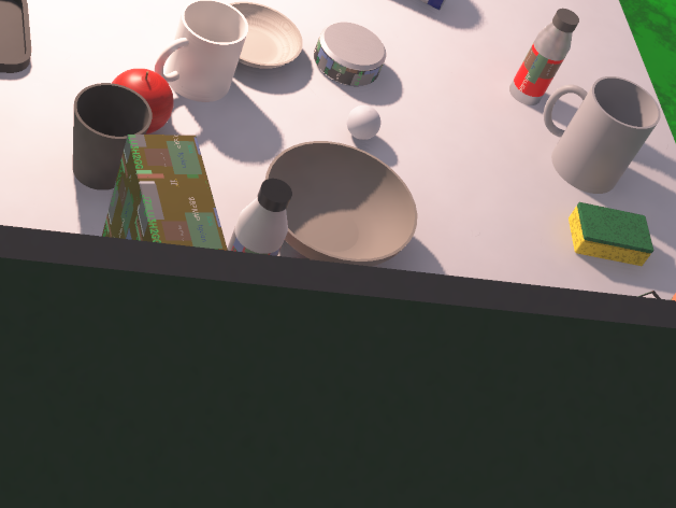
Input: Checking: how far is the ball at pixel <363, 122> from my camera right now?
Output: 1.434 metres.
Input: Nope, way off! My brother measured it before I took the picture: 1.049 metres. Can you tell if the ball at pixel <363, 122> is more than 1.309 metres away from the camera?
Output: No.
